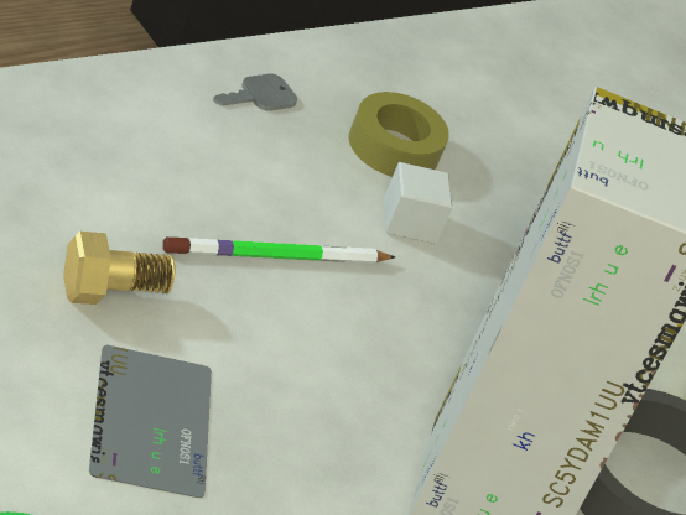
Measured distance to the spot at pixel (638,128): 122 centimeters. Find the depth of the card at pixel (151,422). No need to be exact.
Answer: 134 centimeters.
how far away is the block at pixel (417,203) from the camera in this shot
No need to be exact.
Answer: 153 centimeters.
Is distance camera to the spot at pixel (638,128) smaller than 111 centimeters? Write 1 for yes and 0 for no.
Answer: 0
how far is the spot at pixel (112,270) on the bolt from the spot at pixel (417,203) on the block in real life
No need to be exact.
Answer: 25 centimeters.
